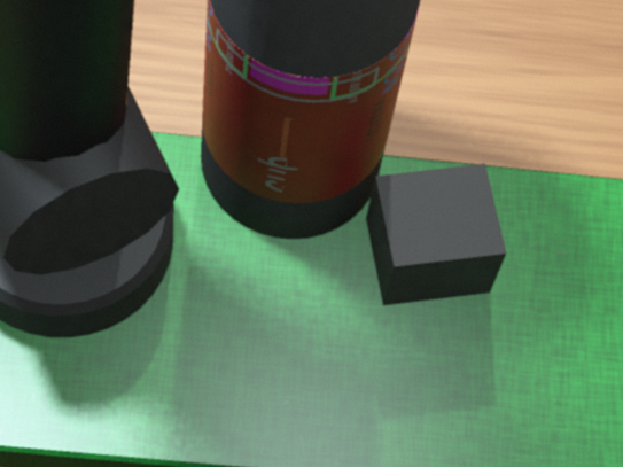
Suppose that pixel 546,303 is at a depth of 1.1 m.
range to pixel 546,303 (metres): 1.1
